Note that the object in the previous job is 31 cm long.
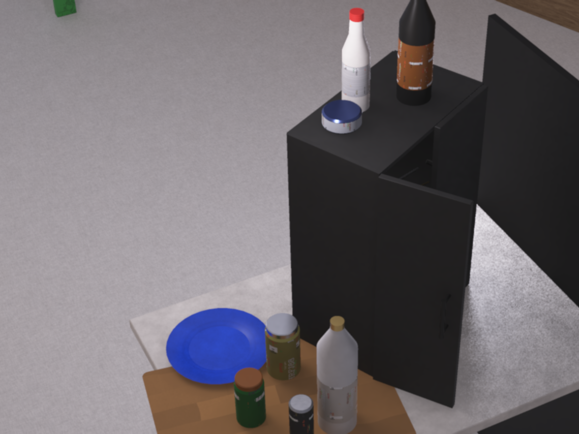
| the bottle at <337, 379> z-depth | 255 cm |
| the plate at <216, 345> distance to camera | 289 cm |
